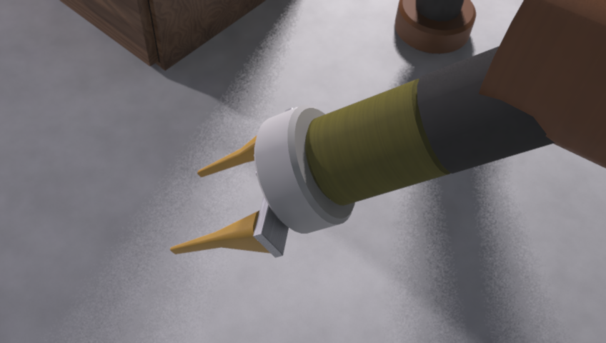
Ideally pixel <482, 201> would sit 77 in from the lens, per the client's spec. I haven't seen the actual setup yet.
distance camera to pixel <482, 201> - 24.6 in
